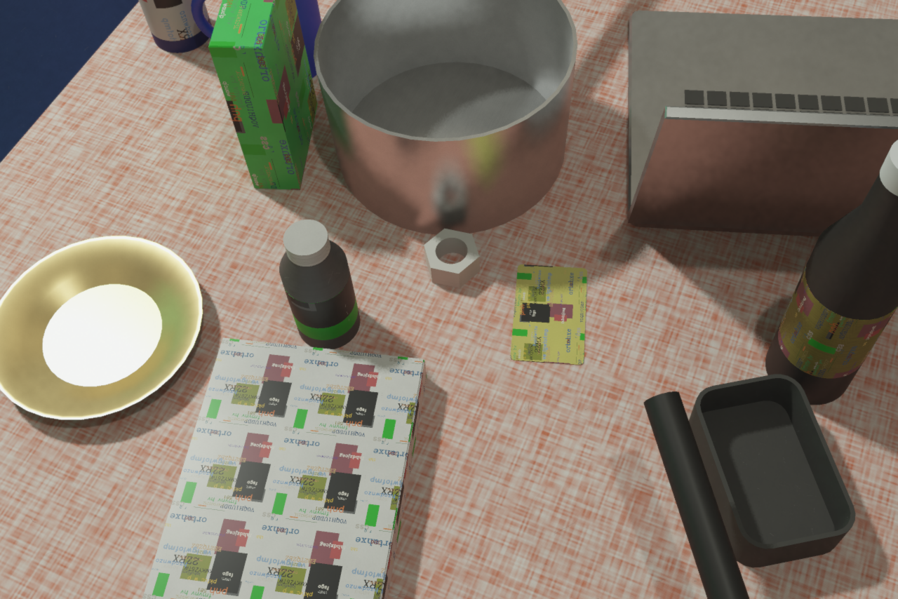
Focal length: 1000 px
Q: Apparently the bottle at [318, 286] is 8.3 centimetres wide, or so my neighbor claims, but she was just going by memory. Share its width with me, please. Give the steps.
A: Distance from the camera ≈ 69.6 cm
Opposite edges: (286, 294), (350, 274)
Size in pixels = √((350 - 286)² + (294 - 274)²) = 67 px
Real size = distance from the camera × size in pixels / focal length = 69.6 × 67 / 1000 = 4.7 cm
